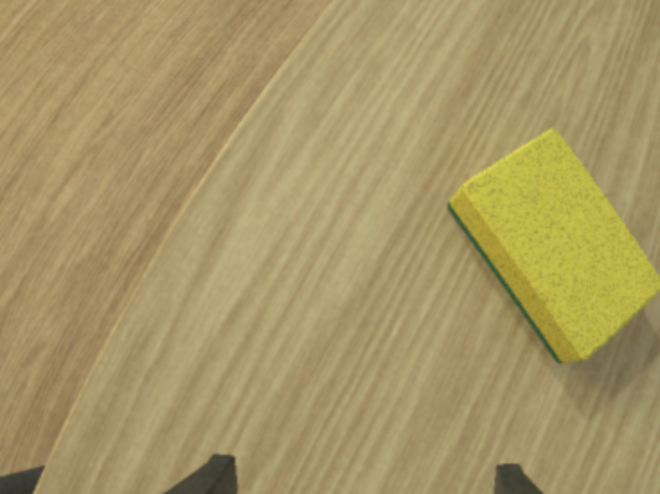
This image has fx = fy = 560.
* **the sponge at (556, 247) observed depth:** 276 millimeters
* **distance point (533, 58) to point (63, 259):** 1147 millimeters
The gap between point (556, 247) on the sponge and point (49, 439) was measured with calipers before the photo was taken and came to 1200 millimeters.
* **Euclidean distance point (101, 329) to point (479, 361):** 1075 millimeters
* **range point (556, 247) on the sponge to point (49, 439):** 1200 millimeters
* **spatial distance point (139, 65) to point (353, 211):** 1254 millimeters
